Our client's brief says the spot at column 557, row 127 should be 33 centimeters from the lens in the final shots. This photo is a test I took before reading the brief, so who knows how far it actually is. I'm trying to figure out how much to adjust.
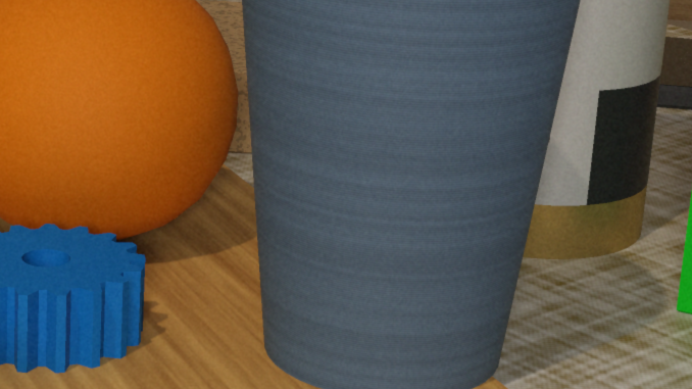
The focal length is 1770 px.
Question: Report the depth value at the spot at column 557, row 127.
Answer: That's 45.6 centimeters.

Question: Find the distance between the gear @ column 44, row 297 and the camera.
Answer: About 37.4 centimeters from the camera.

